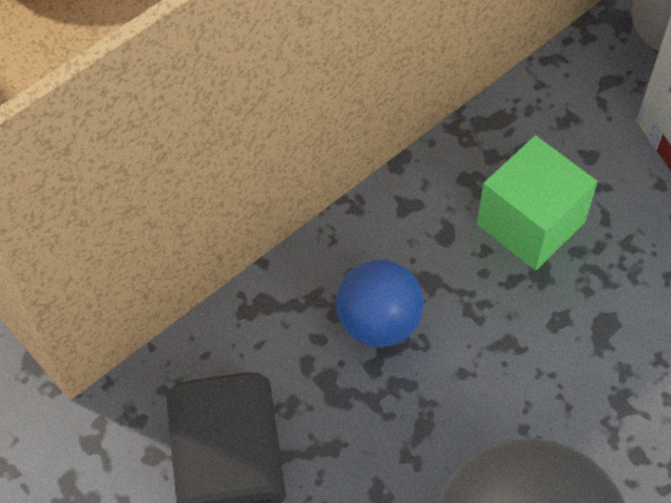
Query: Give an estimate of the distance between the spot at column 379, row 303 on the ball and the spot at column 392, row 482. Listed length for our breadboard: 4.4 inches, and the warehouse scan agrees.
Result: 2.6 inches
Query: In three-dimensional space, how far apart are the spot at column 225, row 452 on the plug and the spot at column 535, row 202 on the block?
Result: 6 inches
